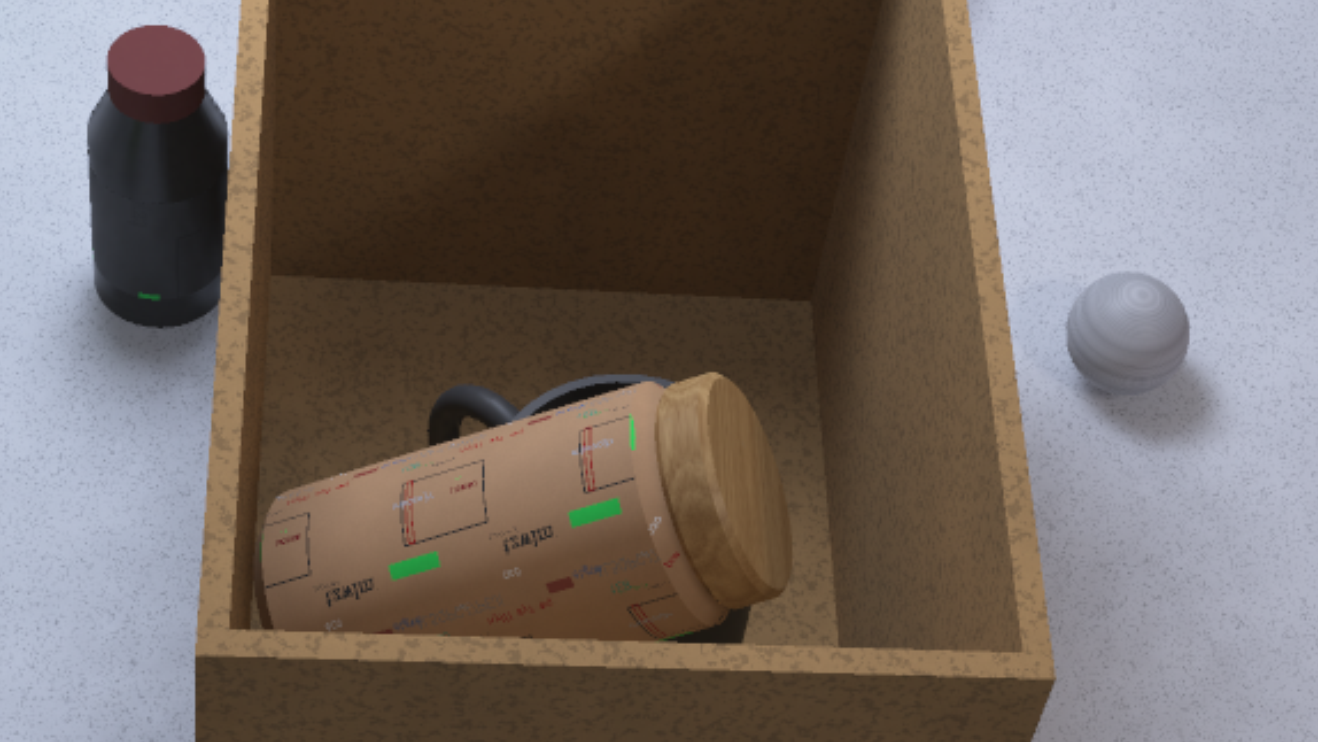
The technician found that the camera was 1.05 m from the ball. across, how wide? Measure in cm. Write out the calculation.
Depth ≈ 105.0 cm (your figure)
Edge pixels: (1066, 333), (1188, 333)
Size in the image = 1188 - 1066 = 122 px
Focal length ≈ 3080 px
Physical size = depth × size in the image / focal length = 105.0 × 122 / 3080 = 4.2 cm
